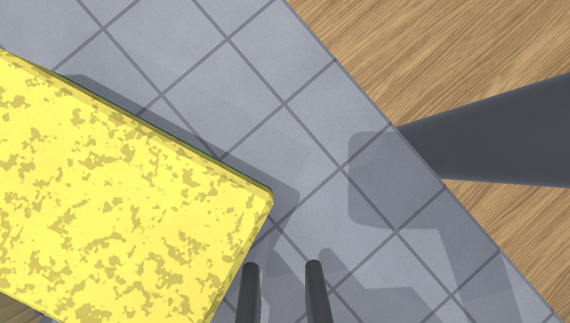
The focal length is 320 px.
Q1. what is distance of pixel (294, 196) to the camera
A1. The distance between the lens and pixel (294, 196) is 11.2 centimeters.

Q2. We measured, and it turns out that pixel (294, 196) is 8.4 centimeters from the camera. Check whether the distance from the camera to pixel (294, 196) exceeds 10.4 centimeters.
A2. No

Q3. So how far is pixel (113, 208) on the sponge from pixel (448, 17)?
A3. The Euclidean distance from pixel (113, 208) on the sponge to pixel (448, 17) measures 72.9 centimeters.

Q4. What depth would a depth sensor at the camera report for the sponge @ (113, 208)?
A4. The depth of the sponge @ (113, 208) is 6.2 centimeters.

